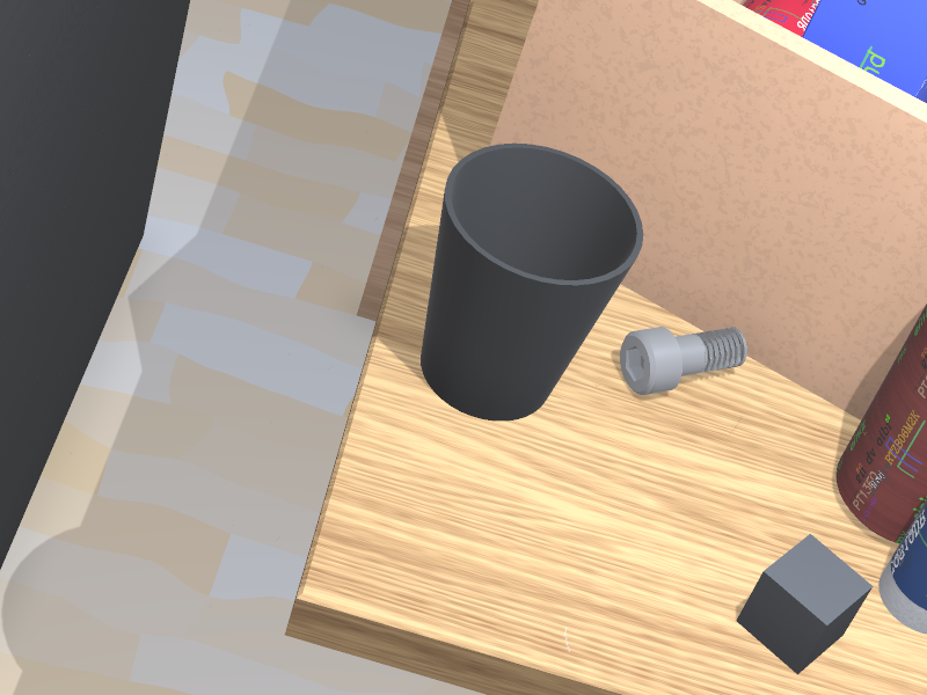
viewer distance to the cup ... 37.4 in.
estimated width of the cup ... 3.2 in.
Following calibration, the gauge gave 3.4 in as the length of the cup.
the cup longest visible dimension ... 3.4 in.
